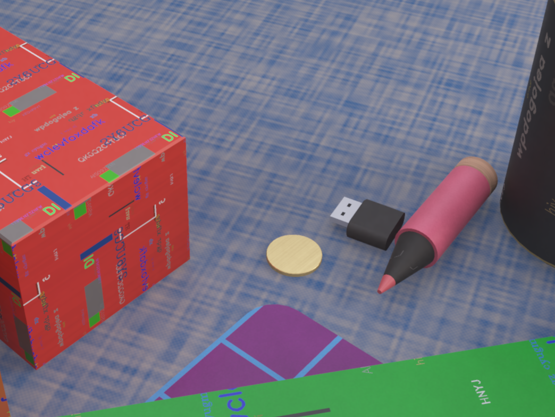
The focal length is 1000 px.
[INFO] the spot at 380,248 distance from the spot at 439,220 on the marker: 2.7 centimetres
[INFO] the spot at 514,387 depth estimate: 32.3 centimetres
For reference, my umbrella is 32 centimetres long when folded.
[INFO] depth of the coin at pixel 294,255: 40 centimetres
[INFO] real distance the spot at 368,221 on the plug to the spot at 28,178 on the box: 14.1 centimetres
